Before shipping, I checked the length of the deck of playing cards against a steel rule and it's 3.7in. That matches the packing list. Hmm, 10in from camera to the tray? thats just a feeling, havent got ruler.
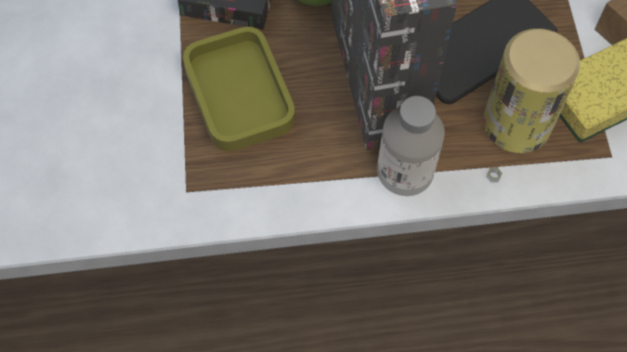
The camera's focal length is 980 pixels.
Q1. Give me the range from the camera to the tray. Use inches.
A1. ~38.4in

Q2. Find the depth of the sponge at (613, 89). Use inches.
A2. ~37.2in

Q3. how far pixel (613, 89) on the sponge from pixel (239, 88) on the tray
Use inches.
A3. ~14.3in

